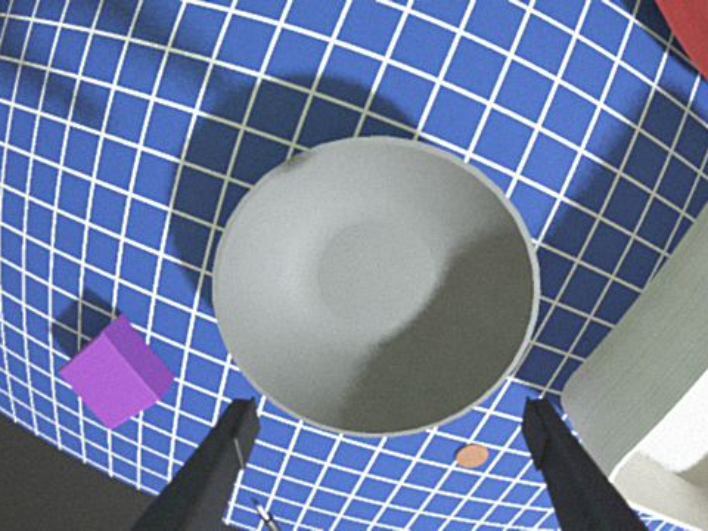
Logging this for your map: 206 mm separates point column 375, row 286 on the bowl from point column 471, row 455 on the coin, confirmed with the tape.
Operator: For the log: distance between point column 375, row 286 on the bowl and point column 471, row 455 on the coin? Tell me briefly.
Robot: It comes to 206 mm.
